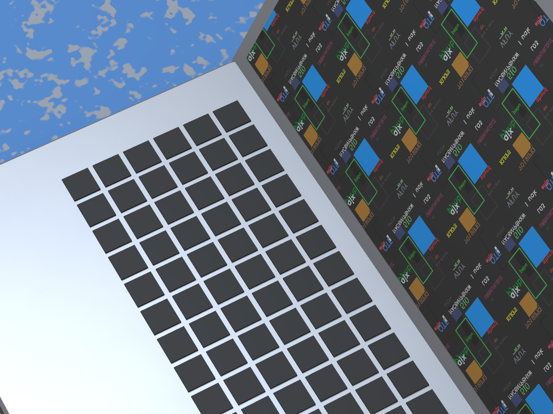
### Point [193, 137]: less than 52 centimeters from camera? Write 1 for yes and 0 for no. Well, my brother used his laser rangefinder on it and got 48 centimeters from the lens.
1.

